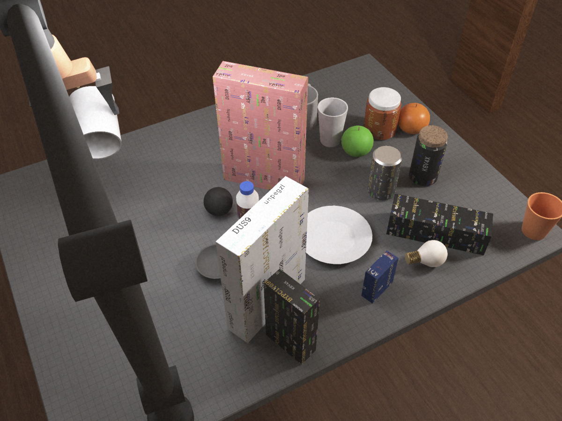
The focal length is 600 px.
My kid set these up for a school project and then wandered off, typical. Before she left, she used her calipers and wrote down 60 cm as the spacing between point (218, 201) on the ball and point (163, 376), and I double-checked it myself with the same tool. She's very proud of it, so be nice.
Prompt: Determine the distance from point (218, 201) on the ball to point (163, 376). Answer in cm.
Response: 60 cm

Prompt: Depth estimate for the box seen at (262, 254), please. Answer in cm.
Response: The depth is 112 cm.

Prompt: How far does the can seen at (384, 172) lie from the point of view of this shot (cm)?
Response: It's 146 cm away.

